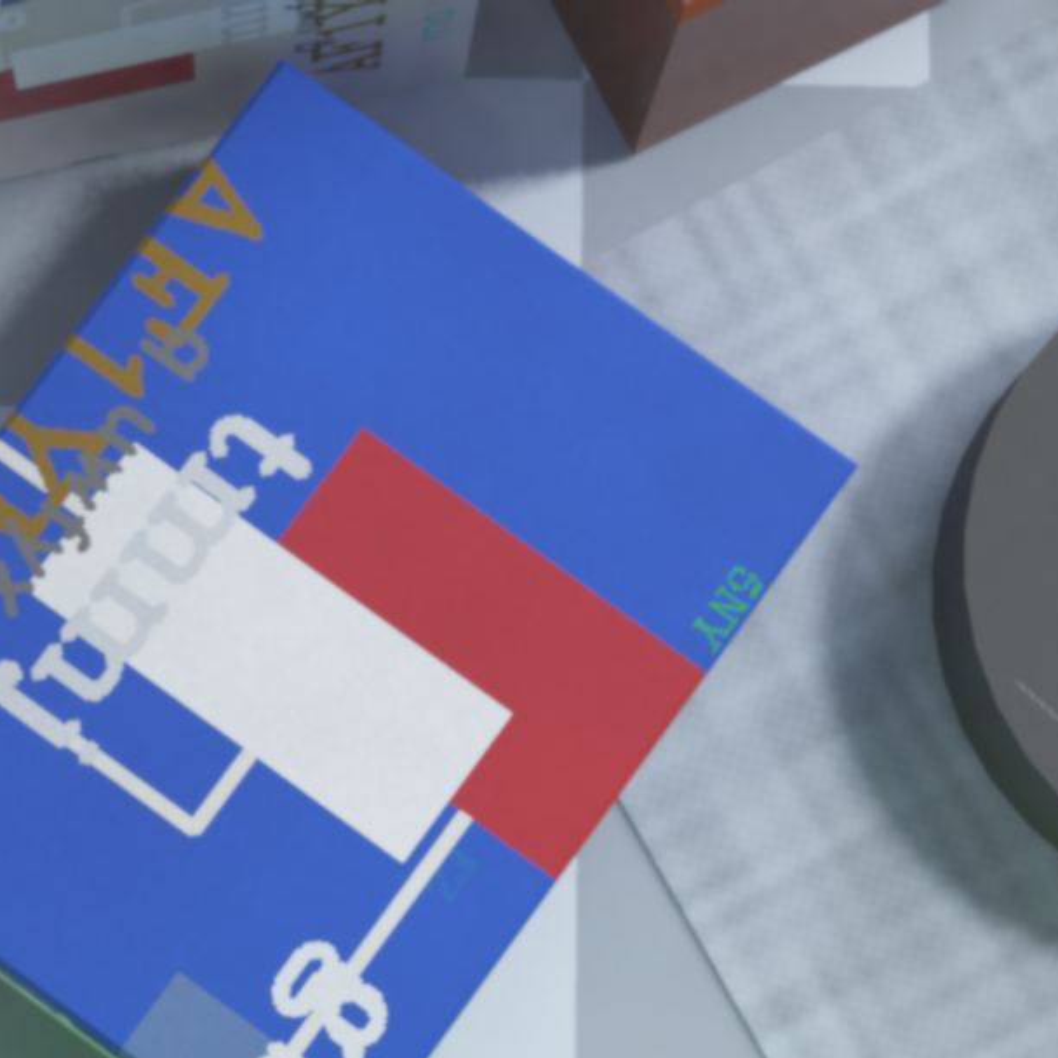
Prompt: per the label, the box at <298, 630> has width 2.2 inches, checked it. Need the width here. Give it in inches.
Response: 2.2 inches.

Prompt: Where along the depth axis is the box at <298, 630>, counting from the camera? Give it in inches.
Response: 11.7 inches.

